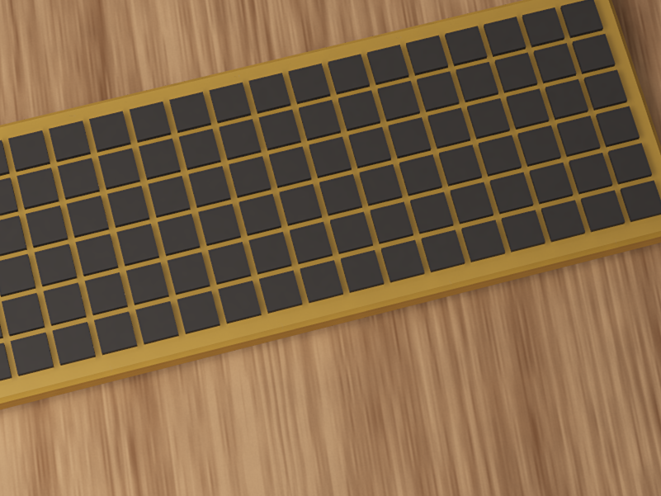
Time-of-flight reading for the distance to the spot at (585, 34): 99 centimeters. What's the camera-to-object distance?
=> 99 centimeters
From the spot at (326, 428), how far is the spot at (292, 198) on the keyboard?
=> 11.2 centimeters
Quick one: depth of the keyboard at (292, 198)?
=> 95.9 centimeters
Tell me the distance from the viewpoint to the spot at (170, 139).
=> 96.9 centimeters
